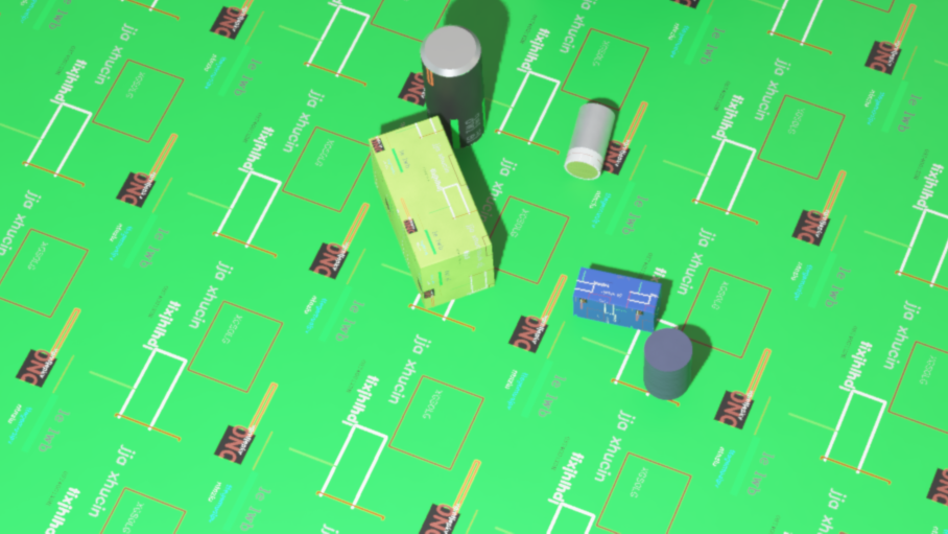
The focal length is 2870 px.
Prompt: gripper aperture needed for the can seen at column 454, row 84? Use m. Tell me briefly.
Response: Just about 0.05 m.

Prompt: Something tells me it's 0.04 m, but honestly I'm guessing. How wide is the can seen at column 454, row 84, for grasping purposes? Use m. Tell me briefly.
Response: Just about 0.05 m.

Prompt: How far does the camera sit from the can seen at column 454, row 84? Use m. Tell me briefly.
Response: It's 2.51 m away.

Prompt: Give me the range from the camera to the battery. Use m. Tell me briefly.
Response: Roughly 2.57 m.

